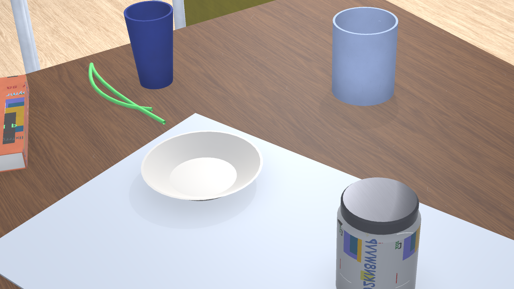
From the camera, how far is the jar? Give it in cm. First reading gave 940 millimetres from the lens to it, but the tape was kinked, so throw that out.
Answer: 76.7 centimeters
